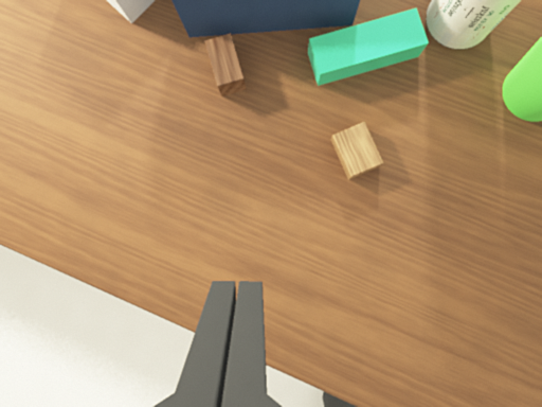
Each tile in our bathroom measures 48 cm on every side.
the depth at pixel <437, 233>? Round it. 39 cm.
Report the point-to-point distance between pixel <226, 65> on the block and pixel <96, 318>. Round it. 92 cm.
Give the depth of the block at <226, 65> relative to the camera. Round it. 38 cm.
